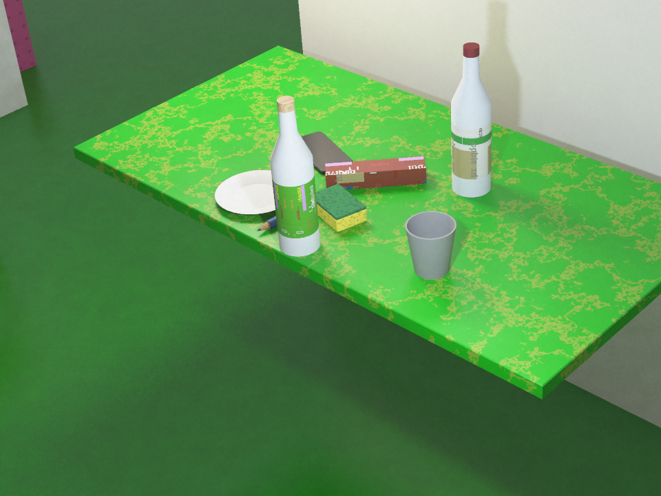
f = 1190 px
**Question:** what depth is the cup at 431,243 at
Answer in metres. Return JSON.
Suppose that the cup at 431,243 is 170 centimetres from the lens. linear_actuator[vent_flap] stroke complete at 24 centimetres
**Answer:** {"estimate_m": 1.7}

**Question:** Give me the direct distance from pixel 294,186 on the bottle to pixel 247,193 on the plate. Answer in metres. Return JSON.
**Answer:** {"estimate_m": 0.24}

